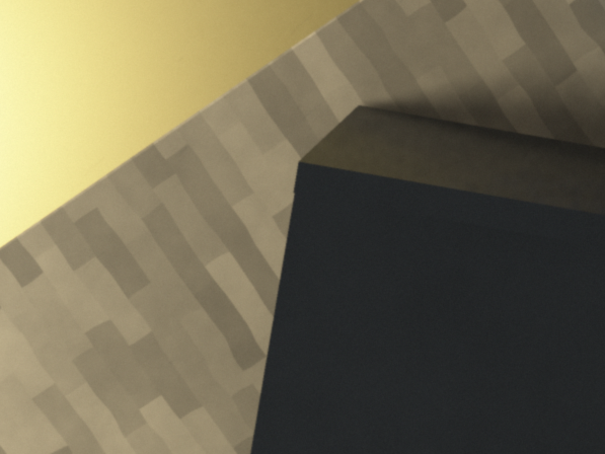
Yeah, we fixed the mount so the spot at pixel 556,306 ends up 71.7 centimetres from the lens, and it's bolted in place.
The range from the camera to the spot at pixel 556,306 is 71.7 centimetres.
